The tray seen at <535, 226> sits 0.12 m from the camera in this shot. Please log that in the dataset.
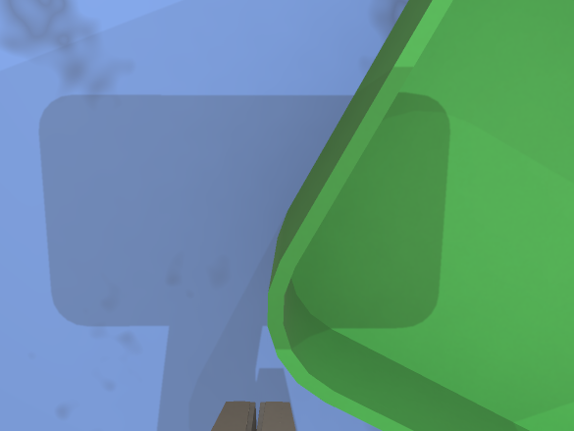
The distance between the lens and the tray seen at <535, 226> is 0.12 m.
